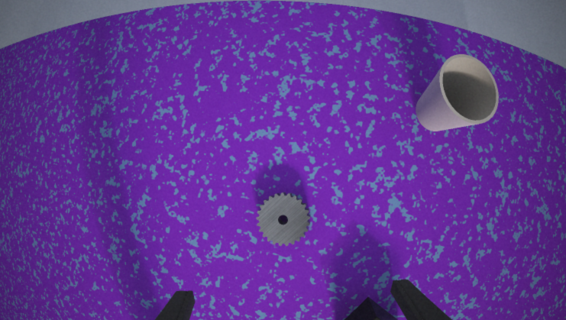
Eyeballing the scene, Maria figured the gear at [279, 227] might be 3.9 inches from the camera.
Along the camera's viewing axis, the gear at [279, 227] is 11.1 inches out.
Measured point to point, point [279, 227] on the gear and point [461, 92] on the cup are 9.6 inches apart.
